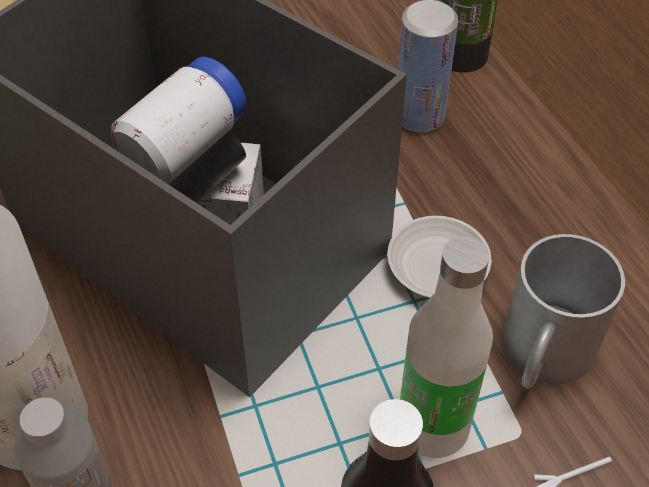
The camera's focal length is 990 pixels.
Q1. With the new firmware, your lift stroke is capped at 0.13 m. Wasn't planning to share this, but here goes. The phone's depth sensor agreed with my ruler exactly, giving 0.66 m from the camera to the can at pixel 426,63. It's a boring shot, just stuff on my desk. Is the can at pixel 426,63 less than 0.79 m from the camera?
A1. yep

